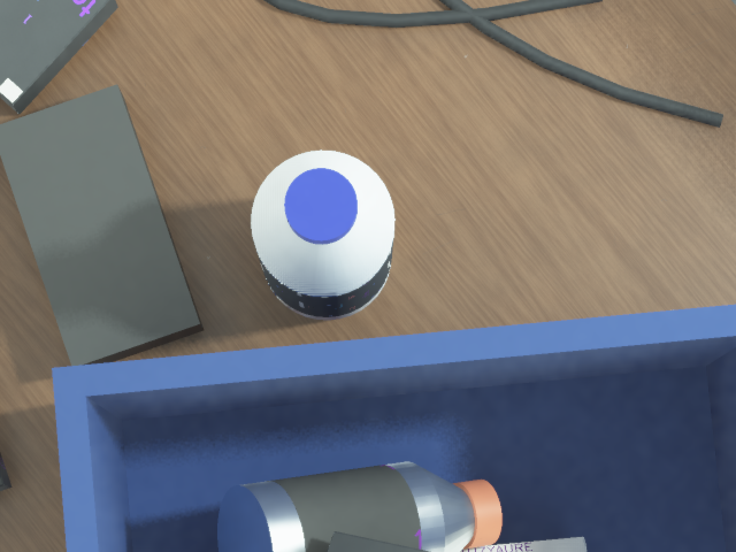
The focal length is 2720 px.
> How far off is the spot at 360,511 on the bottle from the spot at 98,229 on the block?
18.9 cm
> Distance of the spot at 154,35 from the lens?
129.3 cm
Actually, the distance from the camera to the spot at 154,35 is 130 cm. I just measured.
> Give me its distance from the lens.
130 cm
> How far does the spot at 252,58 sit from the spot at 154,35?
4.8 cm
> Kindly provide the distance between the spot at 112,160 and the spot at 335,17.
12.9 cm
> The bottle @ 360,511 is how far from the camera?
117.8 cm
